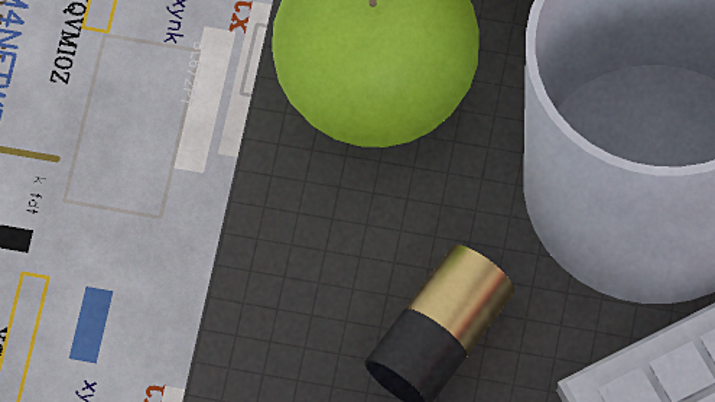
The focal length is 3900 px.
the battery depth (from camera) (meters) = 1.27
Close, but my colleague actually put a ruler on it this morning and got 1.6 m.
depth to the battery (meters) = 1.6
